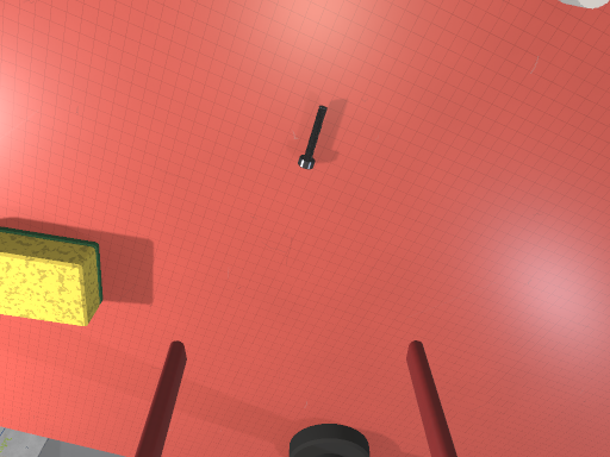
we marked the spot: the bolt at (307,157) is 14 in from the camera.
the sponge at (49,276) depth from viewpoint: 15 in
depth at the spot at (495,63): 13 in
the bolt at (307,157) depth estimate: 14 in
